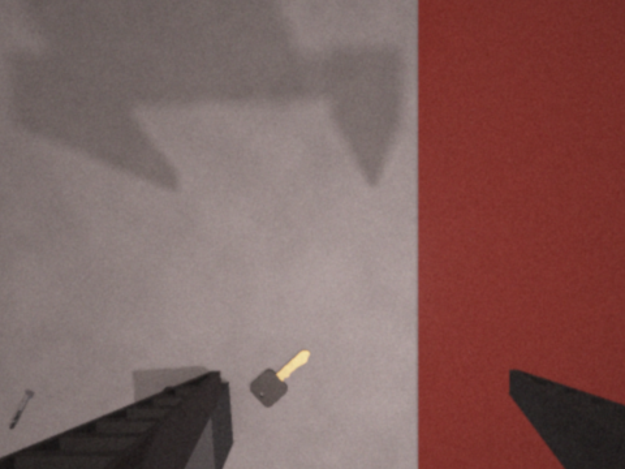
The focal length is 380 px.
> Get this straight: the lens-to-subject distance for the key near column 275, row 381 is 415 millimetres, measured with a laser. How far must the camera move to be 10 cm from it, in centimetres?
31.5 cm
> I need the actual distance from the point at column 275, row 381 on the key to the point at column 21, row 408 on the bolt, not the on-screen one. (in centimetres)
26.9 cm
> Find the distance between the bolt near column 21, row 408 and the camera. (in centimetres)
42.2 cm
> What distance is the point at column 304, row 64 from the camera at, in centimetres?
41 cm
